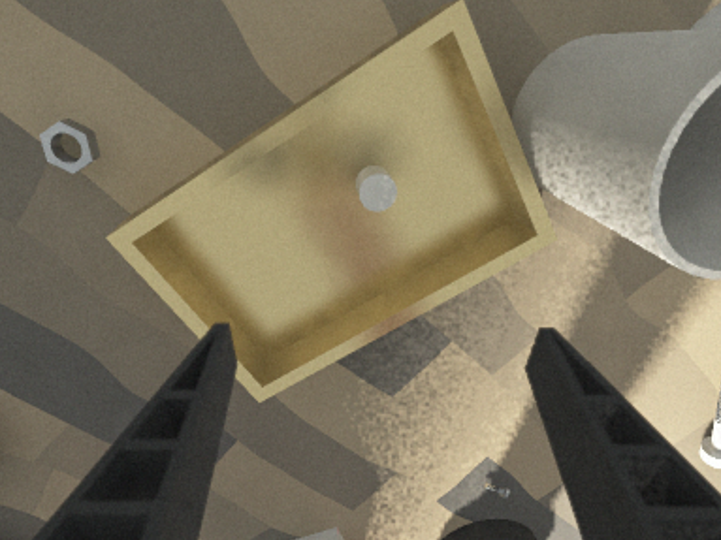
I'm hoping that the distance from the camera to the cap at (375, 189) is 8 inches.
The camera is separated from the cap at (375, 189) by 9 inches.
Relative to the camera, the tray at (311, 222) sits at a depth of 10 inches.
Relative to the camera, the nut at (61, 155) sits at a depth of 8 inches.
